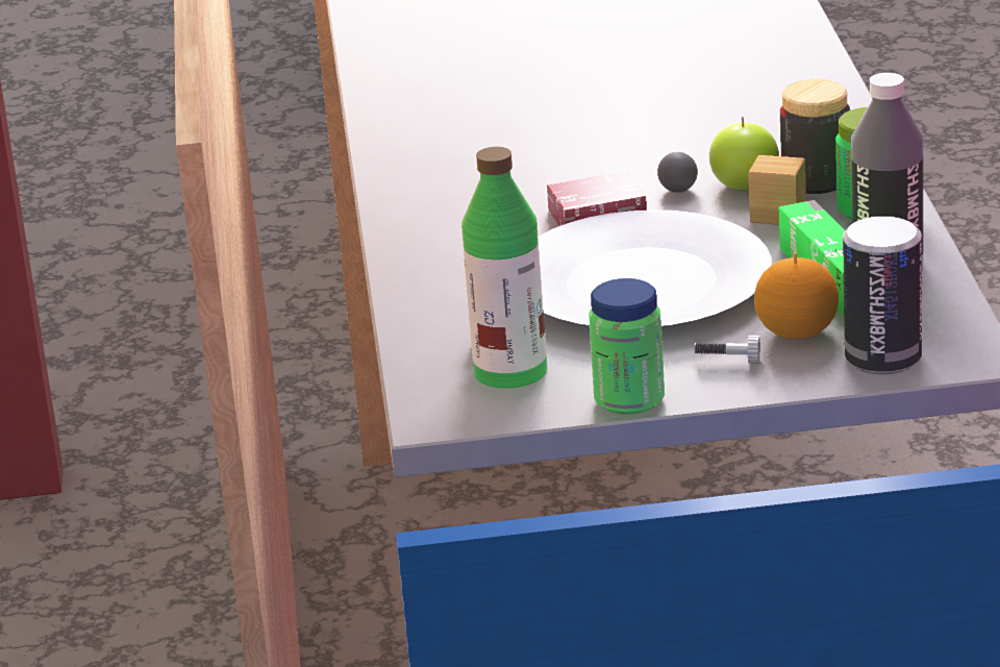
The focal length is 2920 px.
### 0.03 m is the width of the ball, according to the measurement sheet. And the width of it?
0.03 m

